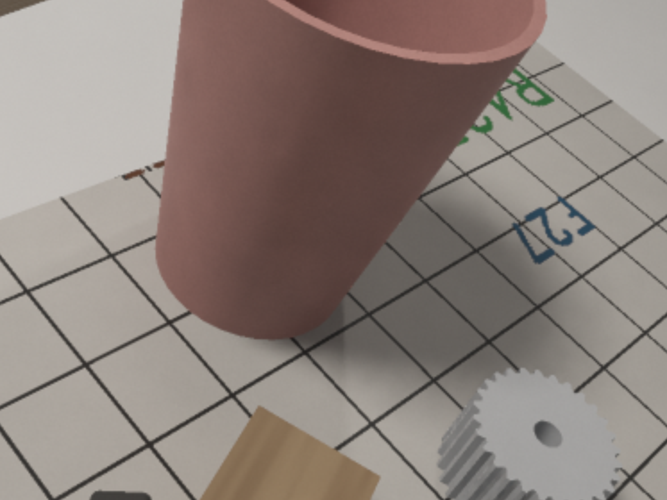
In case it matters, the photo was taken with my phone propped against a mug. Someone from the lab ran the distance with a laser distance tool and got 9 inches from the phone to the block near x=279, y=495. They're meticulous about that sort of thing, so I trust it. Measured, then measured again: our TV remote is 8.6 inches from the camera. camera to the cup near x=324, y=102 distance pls around 8.2 inches
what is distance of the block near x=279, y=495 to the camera 9 inches
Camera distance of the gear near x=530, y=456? around 10 inches
